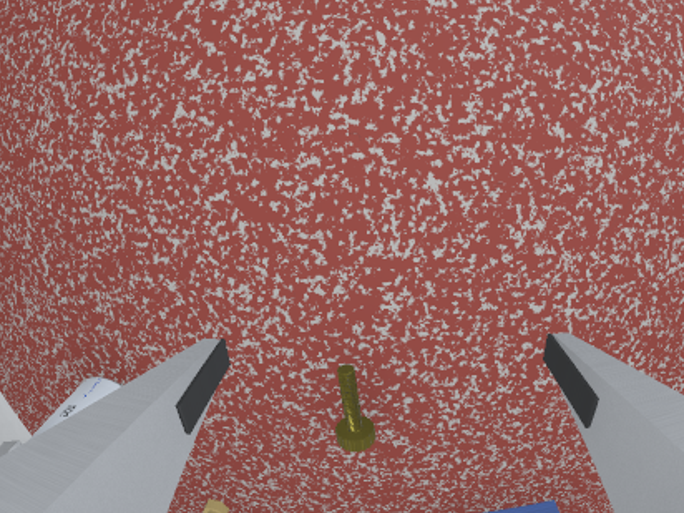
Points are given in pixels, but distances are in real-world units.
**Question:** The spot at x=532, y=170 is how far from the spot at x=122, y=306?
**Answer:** approximately 26cm

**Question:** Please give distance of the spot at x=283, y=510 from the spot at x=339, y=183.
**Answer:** approximately 27cm

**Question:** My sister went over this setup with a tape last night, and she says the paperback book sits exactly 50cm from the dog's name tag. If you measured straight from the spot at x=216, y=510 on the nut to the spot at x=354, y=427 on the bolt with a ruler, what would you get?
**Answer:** approximately 17cm

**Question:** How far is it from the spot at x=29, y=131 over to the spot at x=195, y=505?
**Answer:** approximately 33cm

